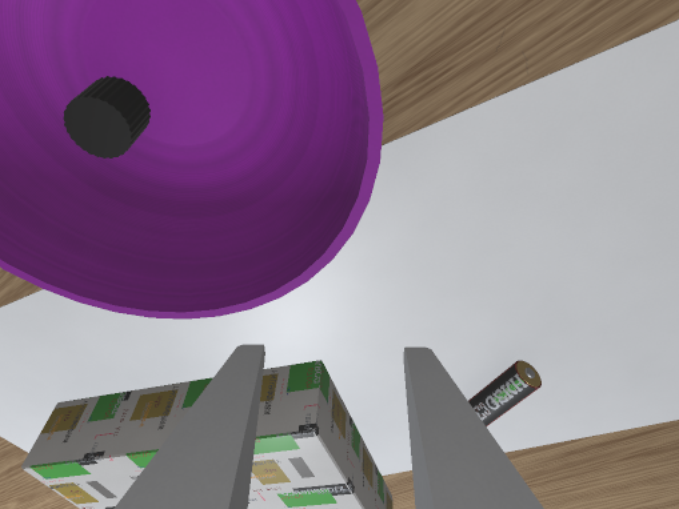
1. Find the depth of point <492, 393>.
~0.22m
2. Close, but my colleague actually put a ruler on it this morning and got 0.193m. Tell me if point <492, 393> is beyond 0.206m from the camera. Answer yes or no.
no
